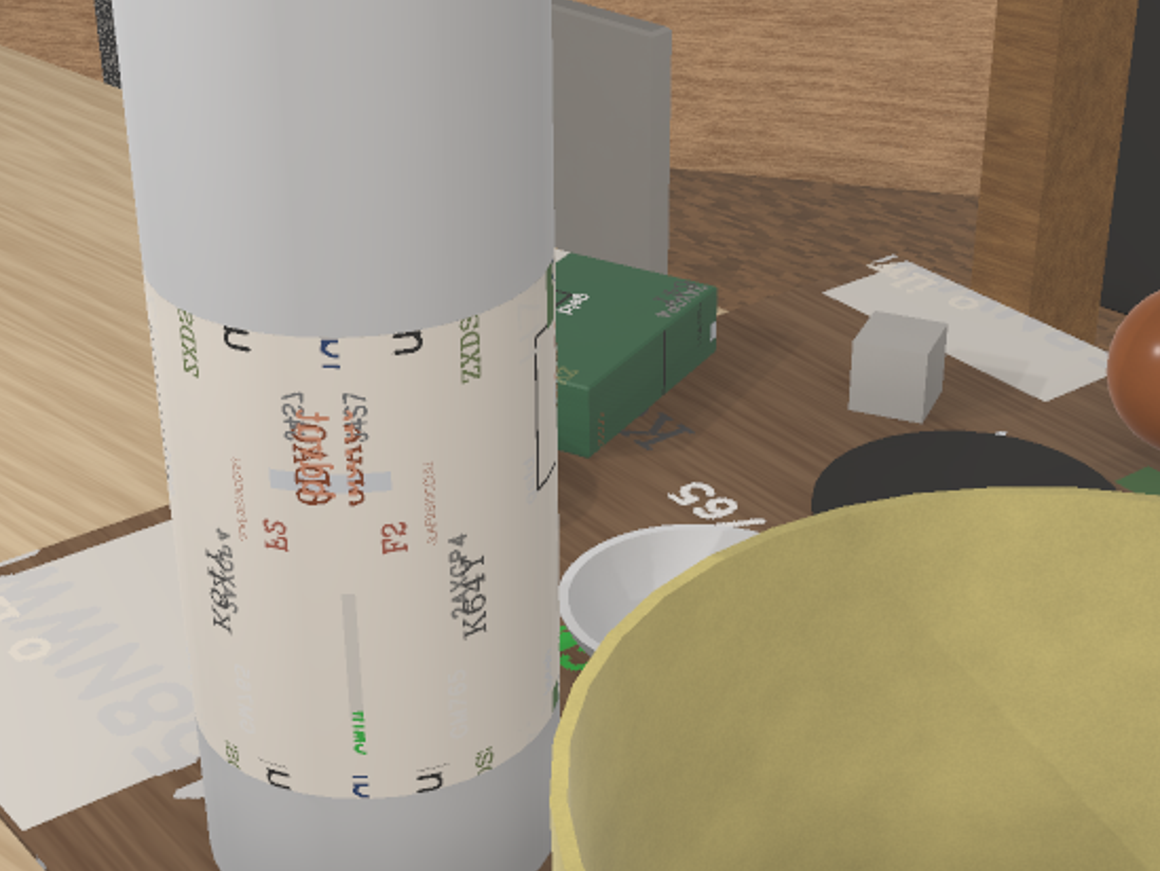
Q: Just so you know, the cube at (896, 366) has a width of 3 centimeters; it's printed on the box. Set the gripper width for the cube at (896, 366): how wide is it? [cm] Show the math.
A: Actual size ≈ 3.0 cm (as stated)
Answer: 3.0 cm
